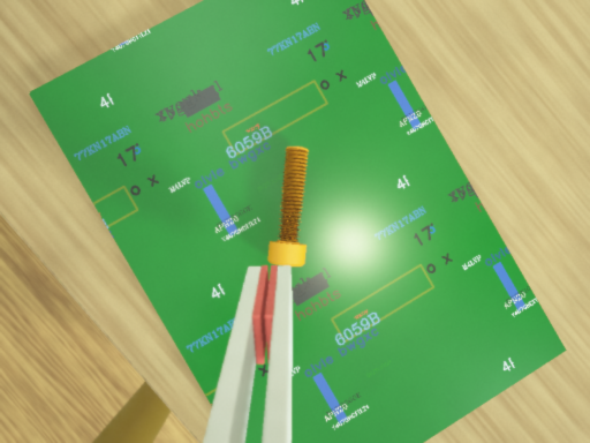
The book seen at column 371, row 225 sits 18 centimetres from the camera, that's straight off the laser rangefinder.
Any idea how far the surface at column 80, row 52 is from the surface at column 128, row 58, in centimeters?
about 3.5 centimeters
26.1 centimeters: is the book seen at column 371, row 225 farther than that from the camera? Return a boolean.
false
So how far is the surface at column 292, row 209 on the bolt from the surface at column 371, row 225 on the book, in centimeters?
about 4.7 centimeters
